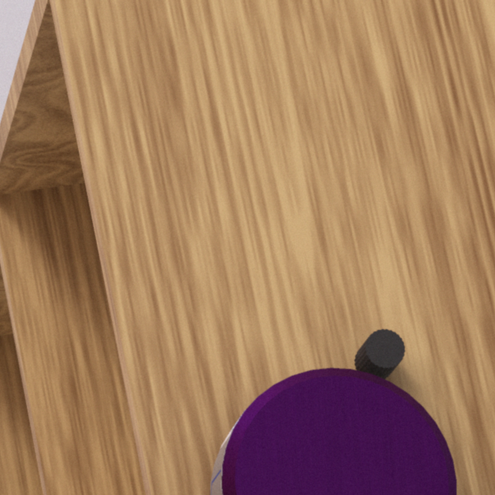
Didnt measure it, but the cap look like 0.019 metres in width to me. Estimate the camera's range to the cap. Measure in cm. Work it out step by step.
Actual span ≈ 1.4 cm
Endpoints: (364, 342), (396, 366)
Apparent span = √((396 − 364)² + (366 − 342)²) = 40 px
Focal length ≈ 3130 px
Distance = focal length × actual span / apparent span = 3130 × 1.4 / 40 = 109.5 cm
